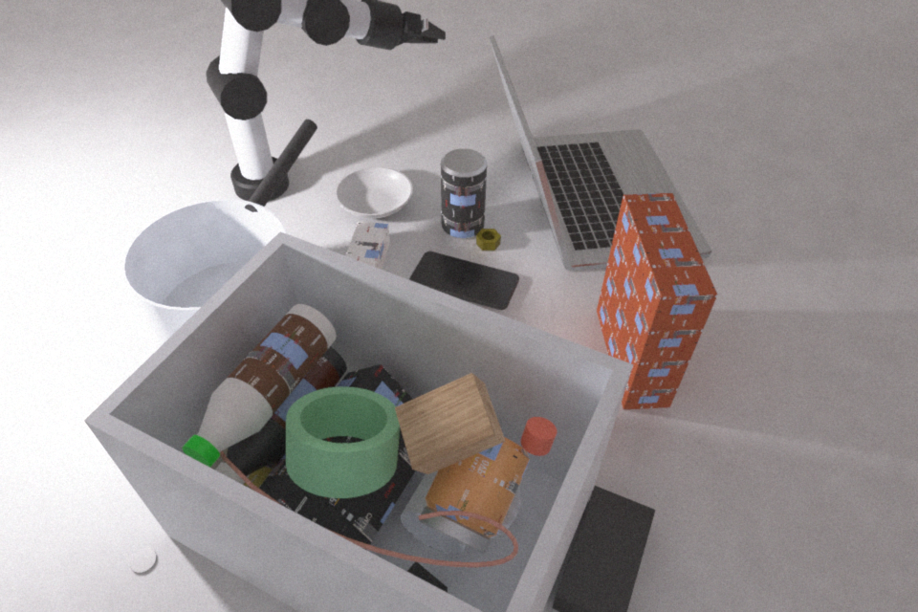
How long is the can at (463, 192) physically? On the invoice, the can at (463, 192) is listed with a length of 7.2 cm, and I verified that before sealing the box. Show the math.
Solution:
True span = 7.2 cm, as given
There's nothing to calculate: the length is 7.2 cm.
